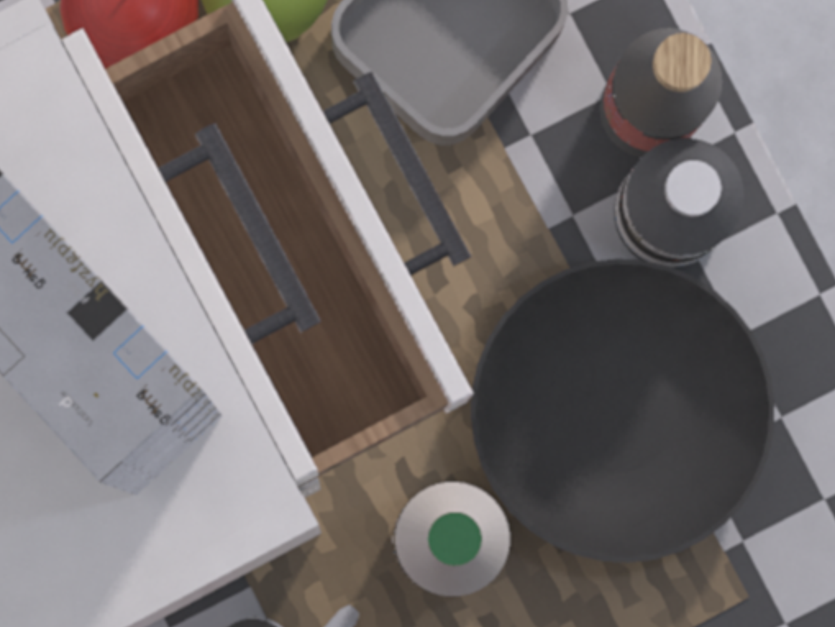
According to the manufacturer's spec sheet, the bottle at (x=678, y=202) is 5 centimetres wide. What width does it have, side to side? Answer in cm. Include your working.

Real span = 5.0 cm, as given
So the width is 5.0 cm.
